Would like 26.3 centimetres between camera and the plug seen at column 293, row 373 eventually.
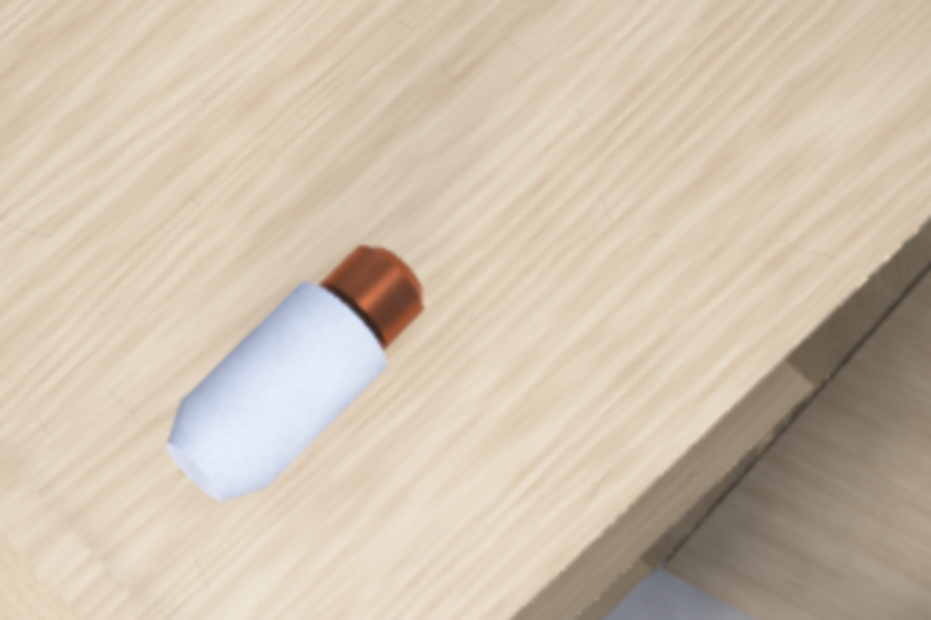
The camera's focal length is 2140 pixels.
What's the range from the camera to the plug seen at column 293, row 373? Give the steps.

Real size ≈ 5.1 cm
Opposite edges: (190, 476), (404, 262)
Apparent size = √((404 - 190)² + (476 - 262)²) = 303 px
Distance from the camera = focal length · real size / apparent size = 2140 · 5.1 / 303 = 36.0 cm
